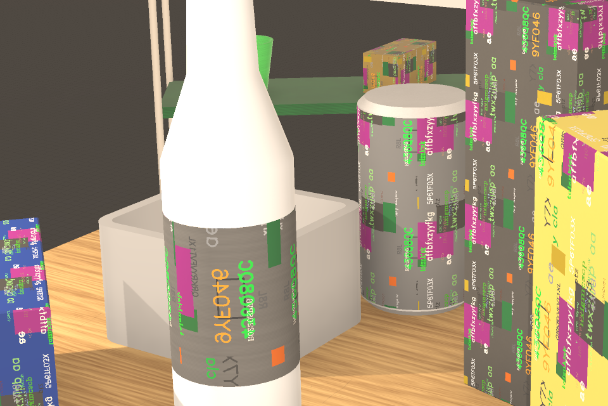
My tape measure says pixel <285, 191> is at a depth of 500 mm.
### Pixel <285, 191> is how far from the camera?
500 mm

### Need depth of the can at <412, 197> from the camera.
628 mm

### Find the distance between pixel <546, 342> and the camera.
397 mm

